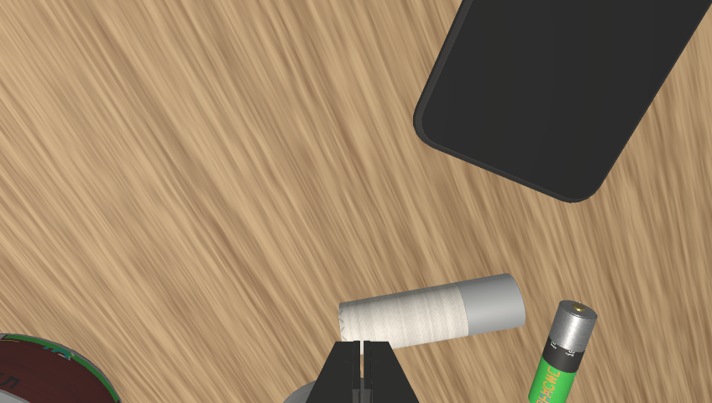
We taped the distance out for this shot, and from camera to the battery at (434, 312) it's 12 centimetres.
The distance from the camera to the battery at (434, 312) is 12 centimetres.
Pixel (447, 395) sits 15 centimetres from the camera.
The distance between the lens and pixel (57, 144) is 12 centimetres.
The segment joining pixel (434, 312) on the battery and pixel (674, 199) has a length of 9 centimetres.
